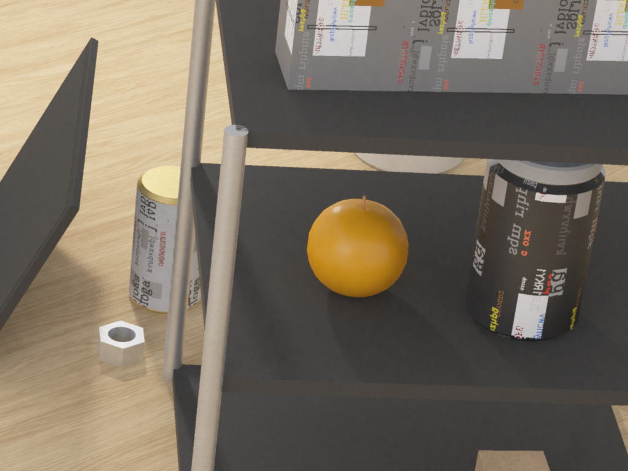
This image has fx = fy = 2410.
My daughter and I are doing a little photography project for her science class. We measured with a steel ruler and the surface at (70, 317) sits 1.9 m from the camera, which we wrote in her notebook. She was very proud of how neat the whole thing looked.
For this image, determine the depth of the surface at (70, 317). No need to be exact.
1.9 m
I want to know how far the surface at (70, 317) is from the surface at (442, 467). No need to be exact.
0.3 m
